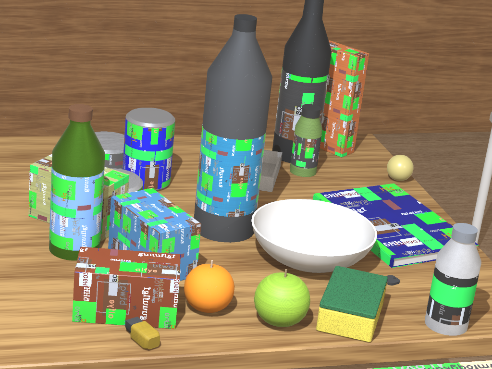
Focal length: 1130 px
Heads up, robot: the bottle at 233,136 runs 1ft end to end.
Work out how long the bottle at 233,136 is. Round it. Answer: 1ft
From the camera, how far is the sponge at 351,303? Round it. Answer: About 4ft
